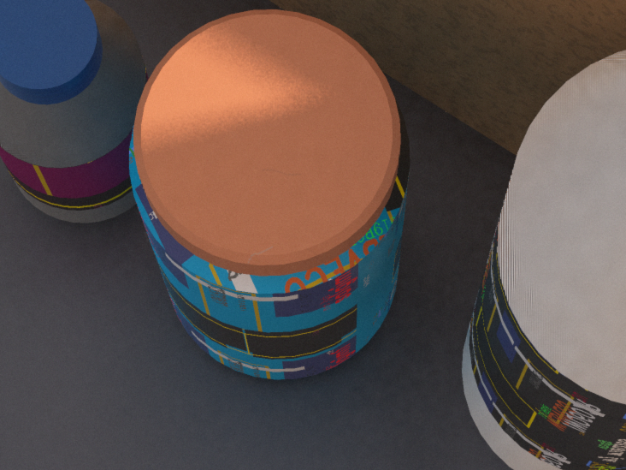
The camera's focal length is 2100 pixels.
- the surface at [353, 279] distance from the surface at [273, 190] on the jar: 4.2 centimetres
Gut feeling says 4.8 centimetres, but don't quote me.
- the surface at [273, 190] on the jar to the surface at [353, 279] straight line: 4.2 centimetres
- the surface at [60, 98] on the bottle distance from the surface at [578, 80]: 16.5 centimetres
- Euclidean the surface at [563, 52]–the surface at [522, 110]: 6.1 centimetres
